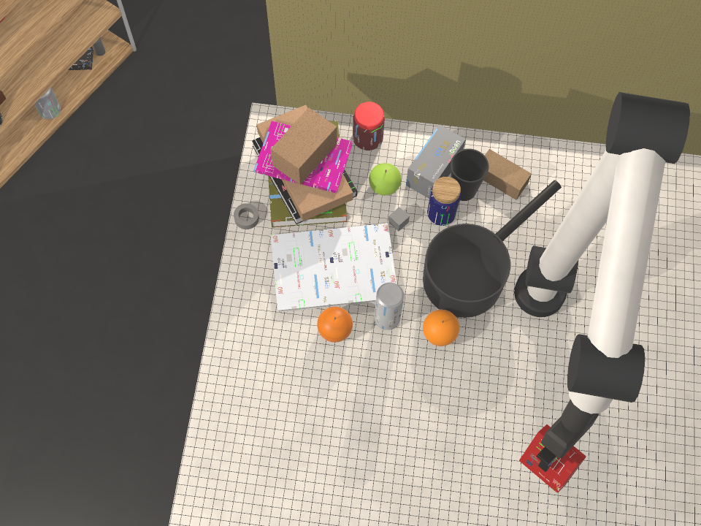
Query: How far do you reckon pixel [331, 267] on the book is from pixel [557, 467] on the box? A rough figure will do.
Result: Around 0.7 m.
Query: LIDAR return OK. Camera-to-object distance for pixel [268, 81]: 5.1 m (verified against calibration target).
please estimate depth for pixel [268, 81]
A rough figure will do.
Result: 5.1 m.
